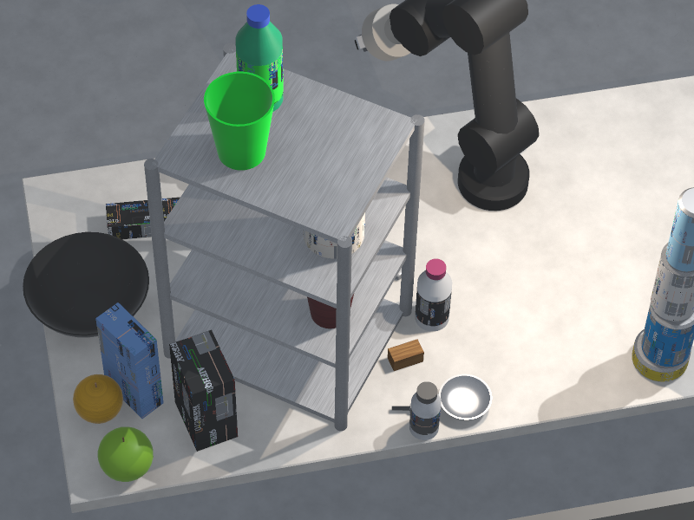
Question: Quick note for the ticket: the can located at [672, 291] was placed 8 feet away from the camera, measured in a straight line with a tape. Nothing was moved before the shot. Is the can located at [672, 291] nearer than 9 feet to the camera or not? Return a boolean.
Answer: True

